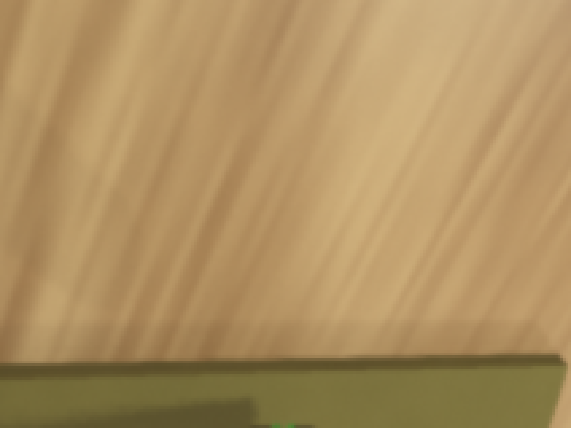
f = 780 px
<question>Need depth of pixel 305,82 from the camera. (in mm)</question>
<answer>~96 mm</answer>
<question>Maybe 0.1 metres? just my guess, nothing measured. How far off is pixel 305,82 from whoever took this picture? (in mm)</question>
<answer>~96 mm</answer>
